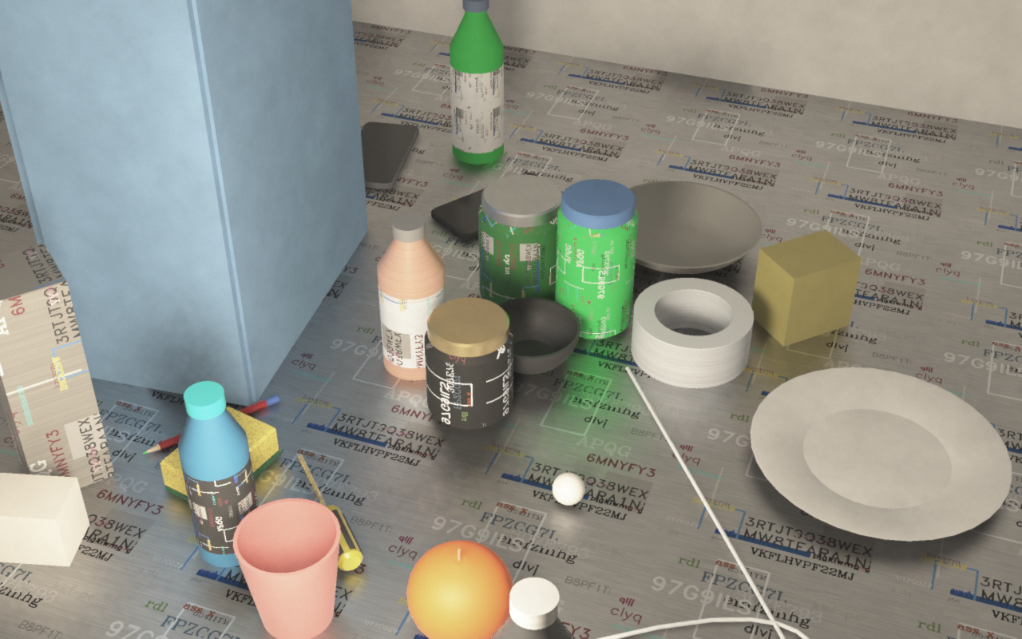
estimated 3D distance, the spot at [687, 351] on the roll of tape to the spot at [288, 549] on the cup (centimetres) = 42.1
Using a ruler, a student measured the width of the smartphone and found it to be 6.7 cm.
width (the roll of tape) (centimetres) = 11.2
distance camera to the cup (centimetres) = 102.4
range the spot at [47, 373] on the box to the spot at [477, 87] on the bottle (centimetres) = 65.6
